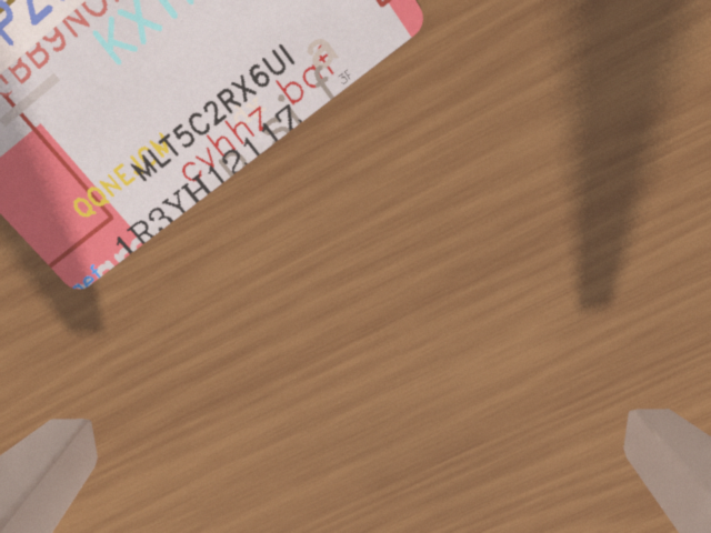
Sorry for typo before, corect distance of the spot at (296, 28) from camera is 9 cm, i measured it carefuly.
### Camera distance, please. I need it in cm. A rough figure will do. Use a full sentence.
The depth at the spot at (296, 28) is 9 cm.

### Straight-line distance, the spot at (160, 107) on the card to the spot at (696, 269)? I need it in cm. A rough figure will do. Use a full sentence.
The straight-line distance between the spot at (160, 107) on the card and the spot at (696, 269) is 9 cm.

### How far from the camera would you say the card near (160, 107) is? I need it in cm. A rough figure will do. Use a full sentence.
Measured from the camera, the card near (160, 107) is 9 cm away.

